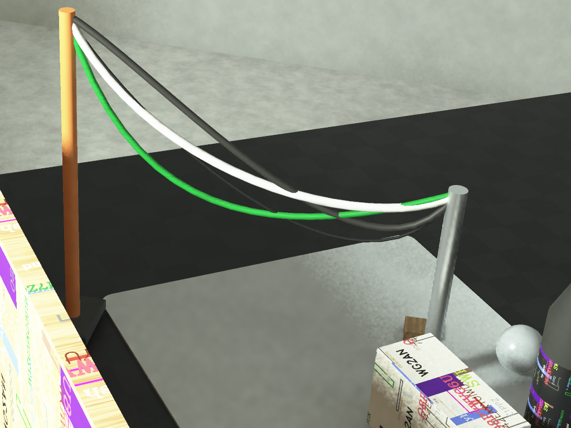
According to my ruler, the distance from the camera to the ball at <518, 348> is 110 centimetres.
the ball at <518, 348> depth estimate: 110 centimetres.
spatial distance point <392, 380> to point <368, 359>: 14 centimetres.
